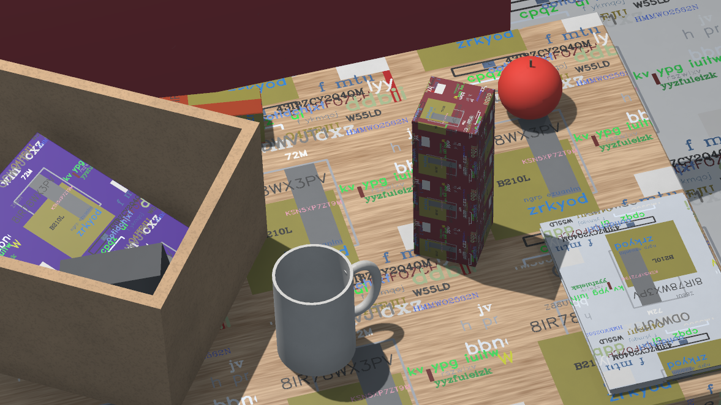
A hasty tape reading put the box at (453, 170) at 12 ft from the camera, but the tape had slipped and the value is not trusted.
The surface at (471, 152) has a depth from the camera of 9.4 ft.
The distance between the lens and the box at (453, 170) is 9.5 ft.
